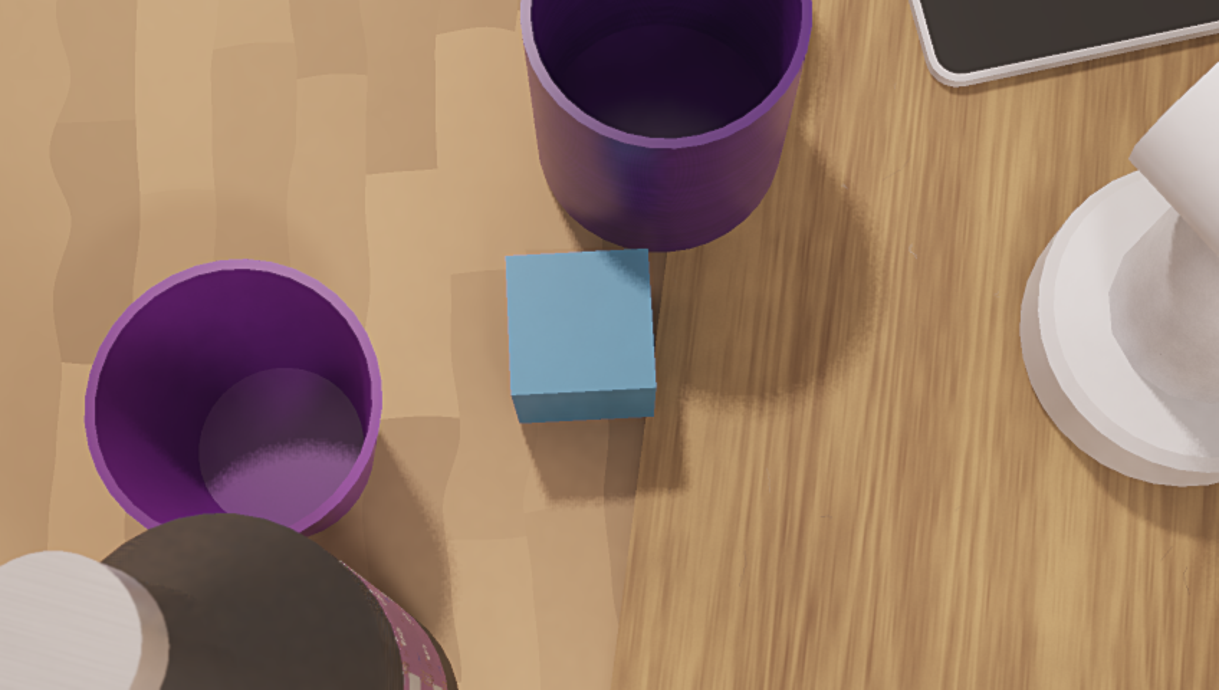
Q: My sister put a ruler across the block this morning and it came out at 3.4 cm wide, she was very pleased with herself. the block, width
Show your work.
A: Physical size ≈ 3.4 cm (as stated)
So the width is 3.4 cm.
